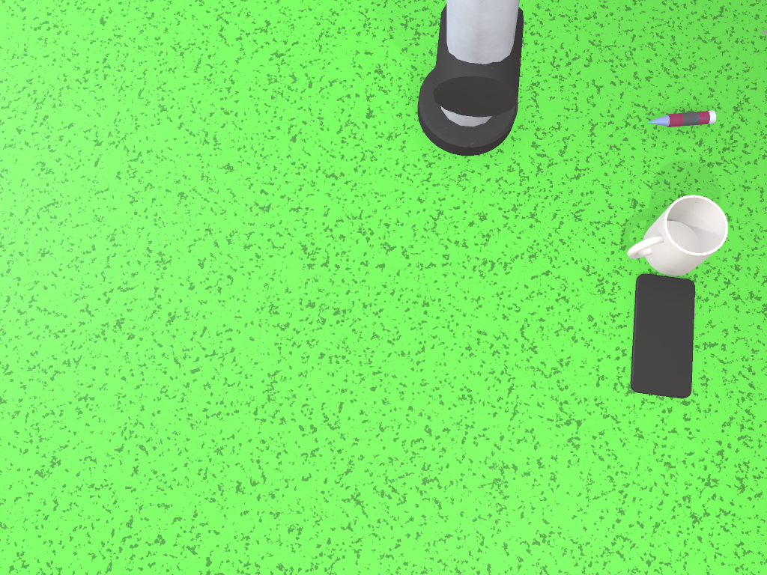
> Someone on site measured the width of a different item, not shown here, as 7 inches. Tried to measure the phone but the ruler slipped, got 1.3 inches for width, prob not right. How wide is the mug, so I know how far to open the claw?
2.8 inches.
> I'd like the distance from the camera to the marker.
46.1 inches.
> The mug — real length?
4.3 inches.
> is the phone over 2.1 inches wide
Yes.
